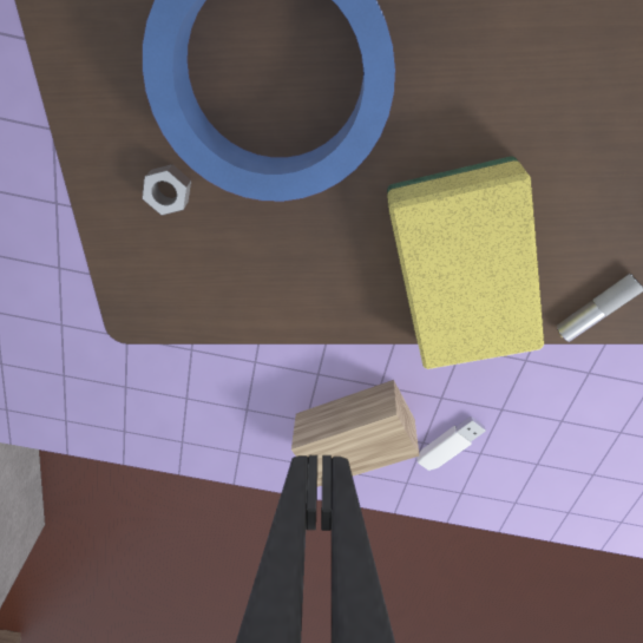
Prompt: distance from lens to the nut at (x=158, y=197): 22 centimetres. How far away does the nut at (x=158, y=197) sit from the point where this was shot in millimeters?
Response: 220

